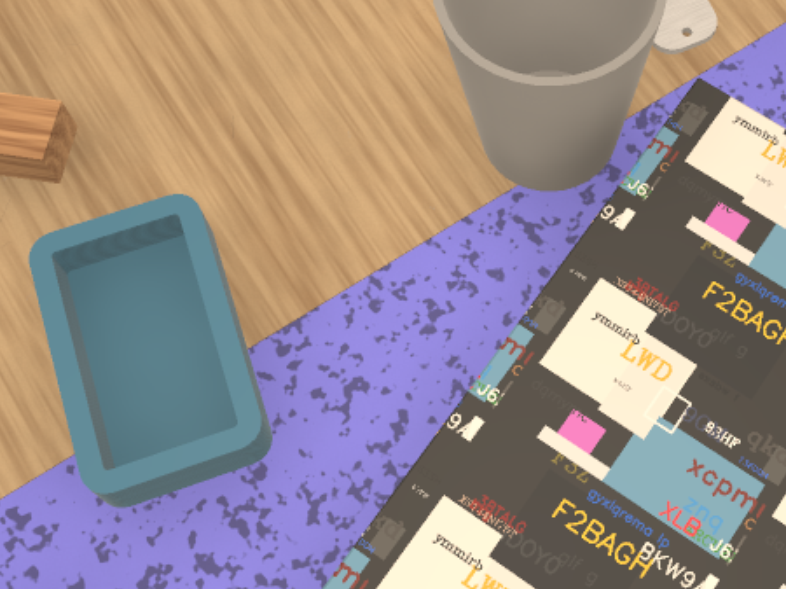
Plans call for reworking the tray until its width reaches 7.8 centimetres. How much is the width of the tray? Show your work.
Distance ≈ 48.3 cm
Edge pixels: (57, 378), (239, 324)
Size in the image = √((239 - 57)² + (378 - 324)²) = 190 px
Focal length ≈ 1450 px
Real size = distance · size in the image / focal length = 48.3 · 190 / 1450 = 6.3 cm
